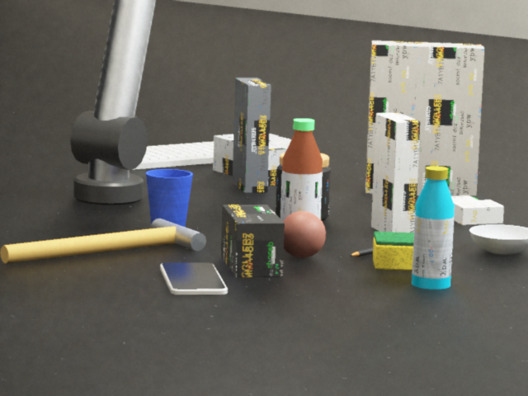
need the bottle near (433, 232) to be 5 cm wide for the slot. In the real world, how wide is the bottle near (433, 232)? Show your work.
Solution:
Distance from the camera ≈ 258.2 cm
Edge pixels: (414, 226), (452, 228)
Size in the image = √((452 − 414)² + (228 − 226)²) = 38 px
Focal length ≈ 1920 px
Real size = distance from the camera × size in the image / focal length = 258.2 × 38 / 1920 = 5.1 cm
